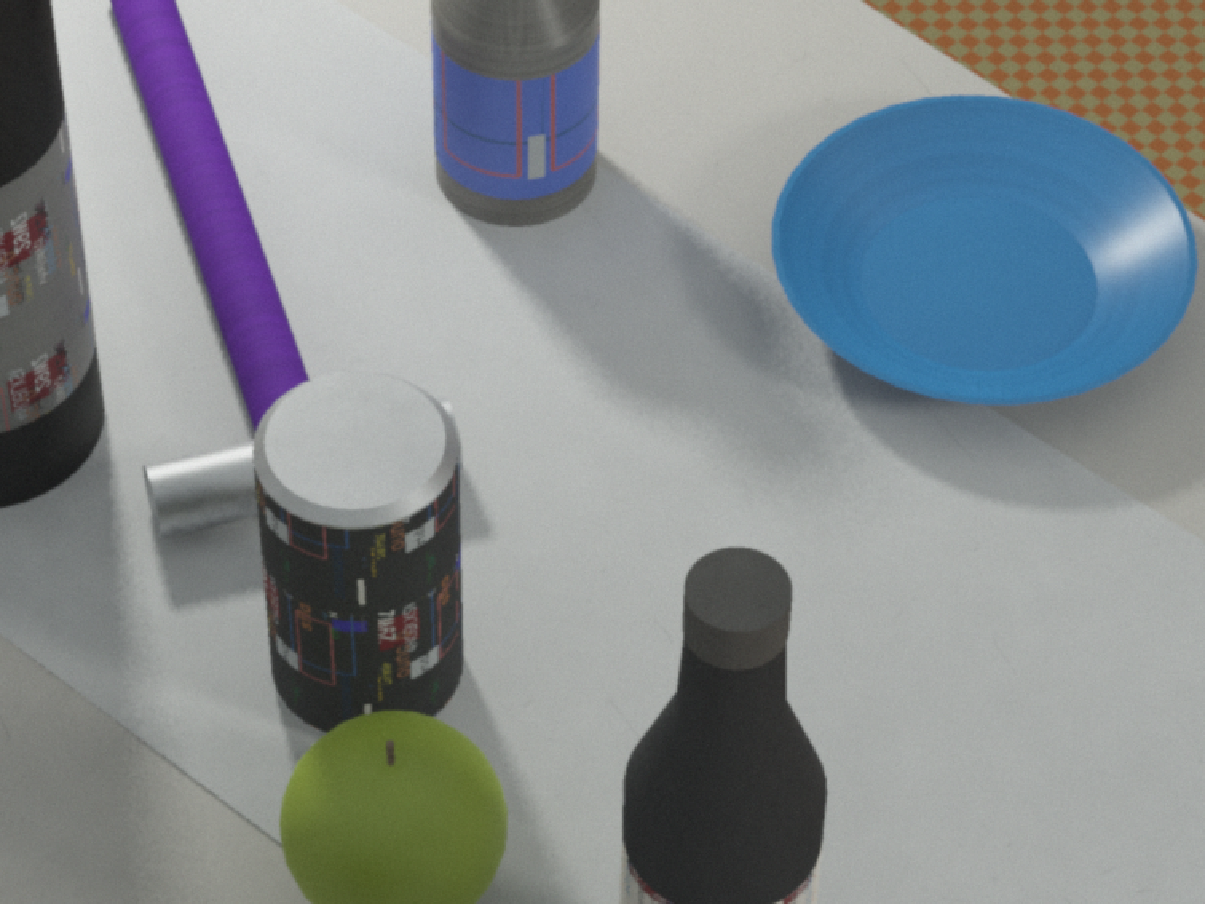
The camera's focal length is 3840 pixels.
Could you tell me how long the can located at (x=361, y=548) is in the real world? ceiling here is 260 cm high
approx. 11.8 cm
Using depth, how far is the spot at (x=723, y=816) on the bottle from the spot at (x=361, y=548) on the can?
approx. 18.3 cm
